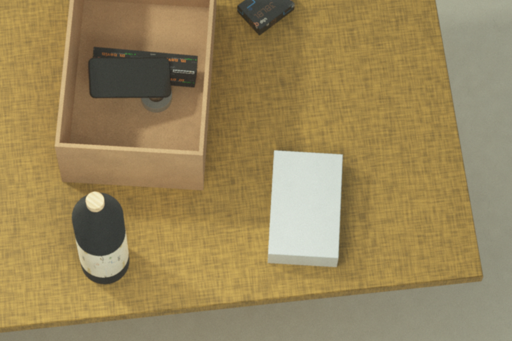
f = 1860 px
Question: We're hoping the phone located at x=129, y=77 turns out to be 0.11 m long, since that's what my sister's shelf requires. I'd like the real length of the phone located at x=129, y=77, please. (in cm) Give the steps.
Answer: Distance from the camera ≈ 339.9 cm
Endpoints: (88, 78), (170, 78)
Span in pixels = 170 − 88 = 82 px
Physical span = distance from the camera × span in pixels / focal length = 339.9 × 82 / 1860 = 15.0 cm
